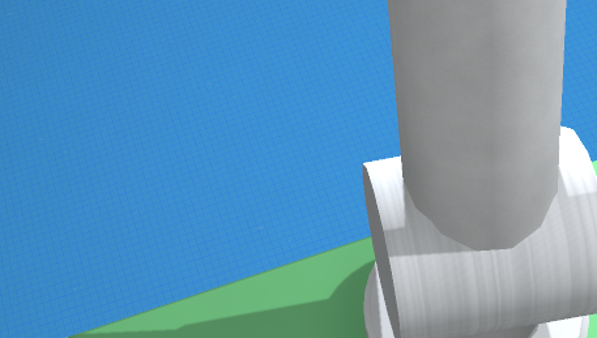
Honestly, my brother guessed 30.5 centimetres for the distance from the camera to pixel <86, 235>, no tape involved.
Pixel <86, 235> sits 142.1 centimetres from the camera.
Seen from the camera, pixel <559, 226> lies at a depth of 49.6 centimetres.
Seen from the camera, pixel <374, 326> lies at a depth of 59.8 centimetres.
